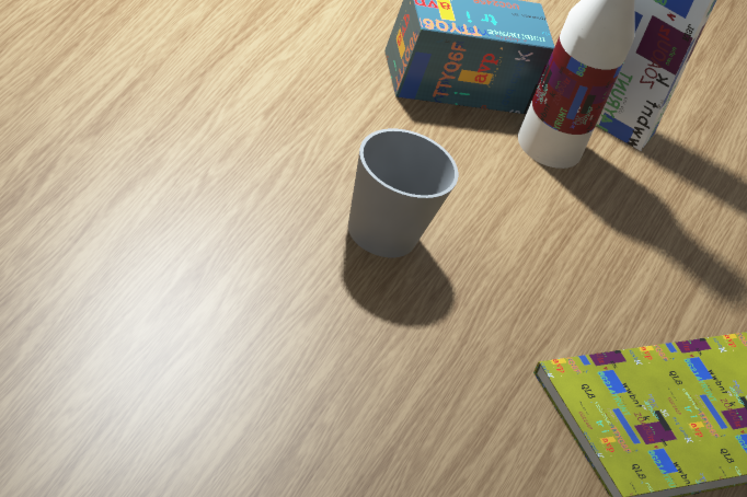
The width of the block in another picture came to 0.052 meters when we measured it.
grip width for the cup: 0.07 meters
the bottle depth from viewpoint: 2.1 meters
